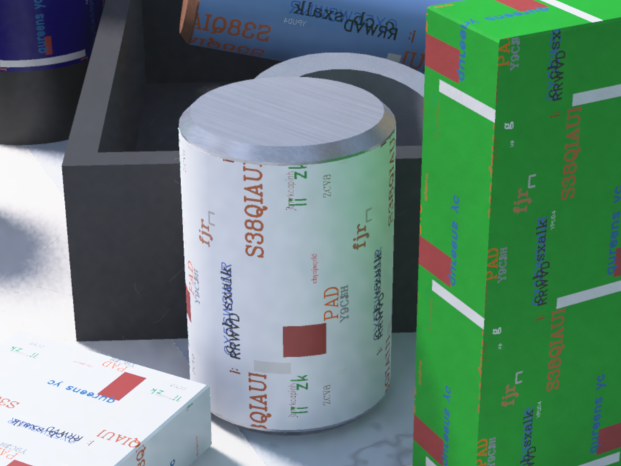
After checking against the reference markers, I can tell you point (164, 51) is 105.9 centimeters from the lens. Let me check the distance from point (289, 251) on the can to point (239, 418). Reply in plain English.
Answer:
The vector from point (289, 251) on the can to point (239, 418) has a length of 8.9 centimeters.
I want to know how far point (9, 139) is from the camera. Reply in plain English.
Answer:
Point (9, 139) is at a depth of 97.2 centimeters.
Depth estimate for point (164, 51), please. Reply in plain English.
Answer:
The camera sees point (164, 51) at a depth of 105.9 centimeters.
